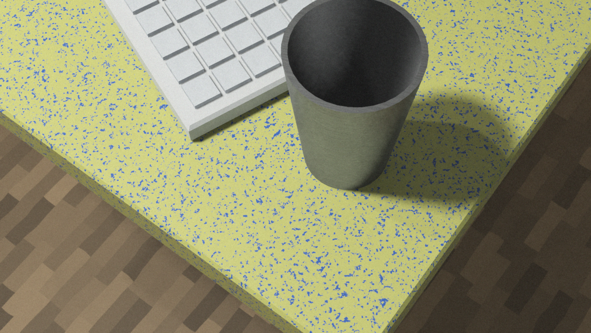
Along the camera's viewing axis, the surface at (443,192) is 45 centimeters out.
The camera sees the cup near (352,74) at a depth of 44 centimeters.
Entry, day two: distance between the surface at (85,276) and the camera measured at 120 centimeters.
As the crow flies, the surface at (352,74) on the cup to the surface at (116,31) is 16 centimeters.
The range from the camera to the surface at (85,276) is 120 centimeters.
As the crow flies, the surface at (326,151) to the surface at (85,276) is 85 centimeters.
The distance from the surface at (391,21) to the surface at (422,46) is 3 centimeters.
